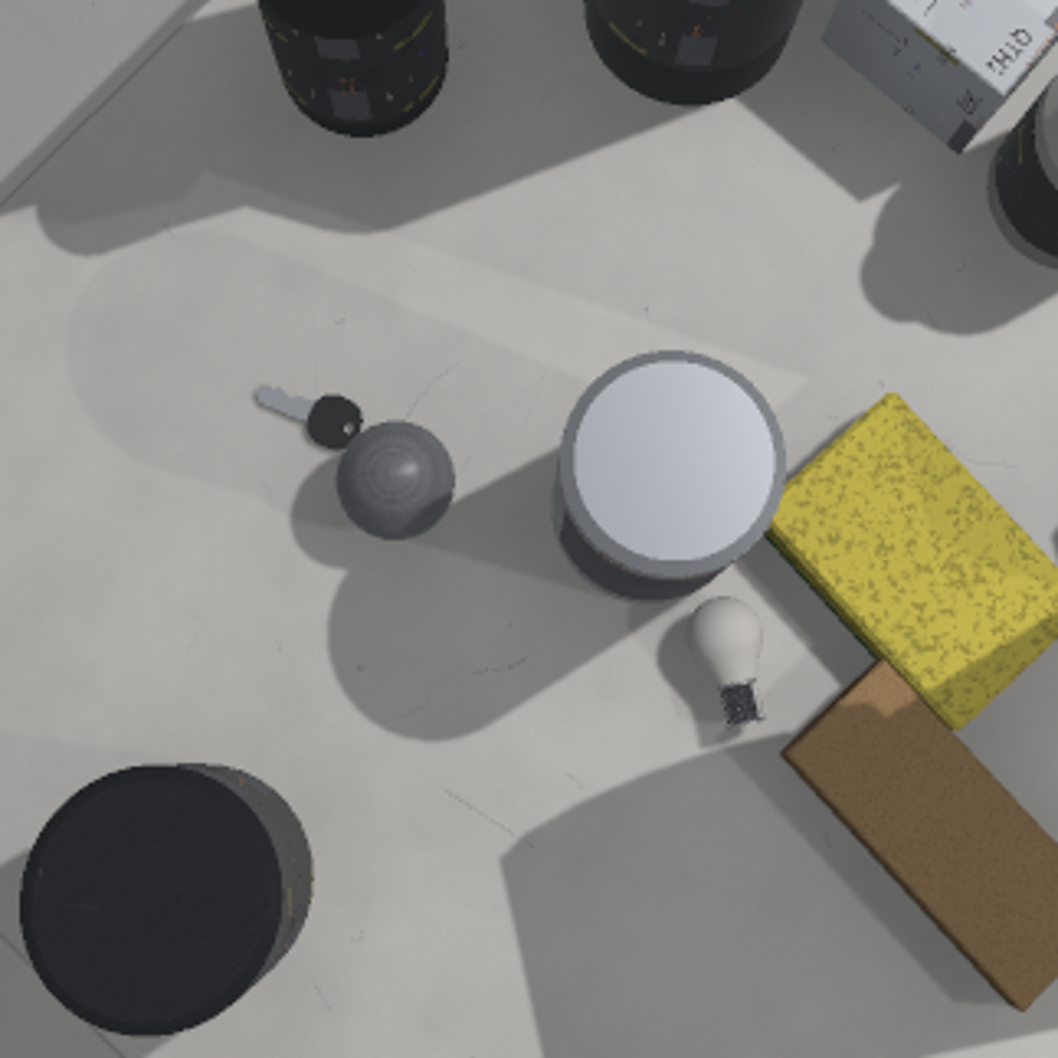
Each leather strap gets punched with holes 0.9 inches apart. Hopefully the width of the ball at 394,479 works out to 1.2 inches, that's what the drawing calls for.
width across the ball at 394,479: 1.5 inches
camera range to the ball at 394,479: 27.8 inches
